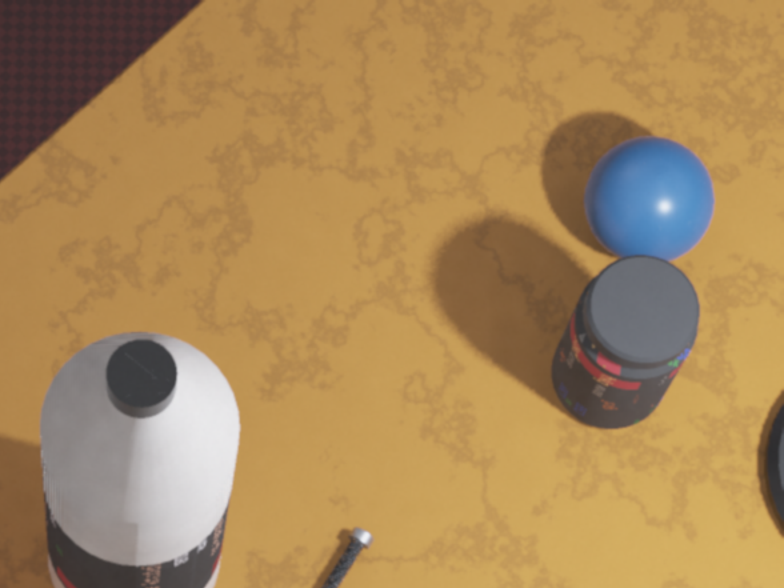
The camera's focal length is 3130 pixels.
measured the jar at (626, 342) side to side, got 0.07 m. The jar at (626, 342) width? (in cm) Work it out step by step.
True span ≈ 7.0 cm (given)
There's nothing to calculate: the width is 7.0 cm.
